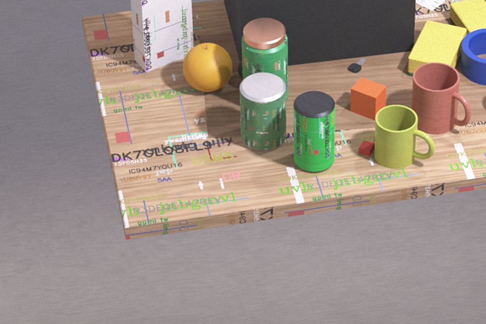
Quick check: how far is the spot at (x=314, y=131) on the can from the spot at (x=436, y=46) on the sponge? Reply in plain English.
The distance is about 1.2 feet.

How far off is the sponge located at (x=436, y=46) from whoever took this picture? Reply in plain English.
Close to 11.5 feet.

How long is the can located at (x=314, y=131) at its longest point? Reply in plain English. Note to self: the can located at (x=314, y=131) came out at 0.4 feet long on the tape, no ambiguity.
It's 0.4 feet, as stated.

